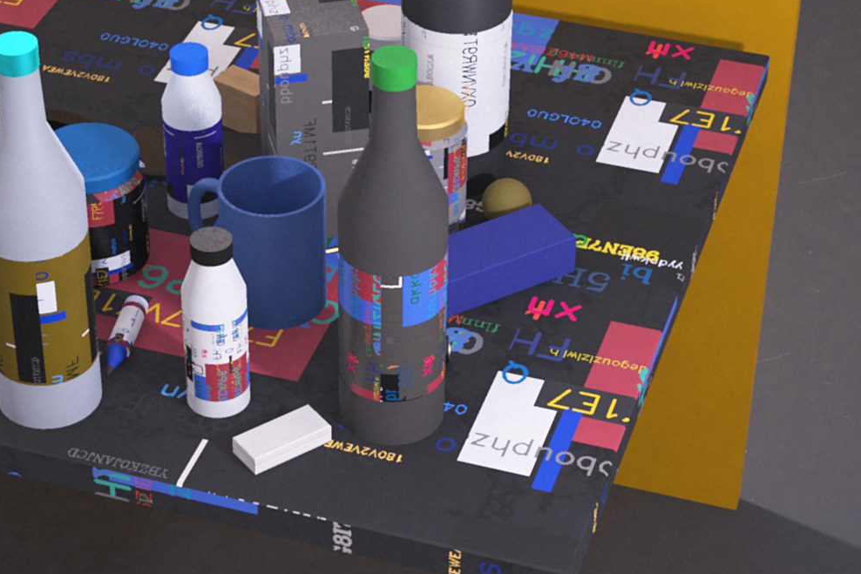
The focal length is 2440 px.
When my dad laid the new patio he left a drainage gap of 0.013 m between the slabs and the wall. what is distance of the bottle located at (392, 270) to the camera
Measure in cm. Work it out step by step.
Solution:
True size ≈ 7.4 cm
Endpoints: (338, 245), (447, 245)
Apparent size = 447 - 338 = 109 px
Distance from the camera = focal length · true size / apparent size = 2440 · 7.4 / 109 = 165.7 cm
